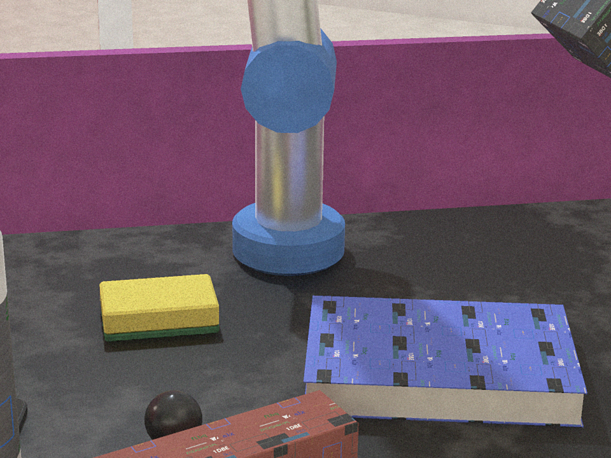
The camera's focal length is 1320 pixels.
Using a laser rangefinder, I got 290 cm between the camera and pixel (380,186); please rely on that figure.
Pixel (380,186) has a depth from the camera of 290 cm.
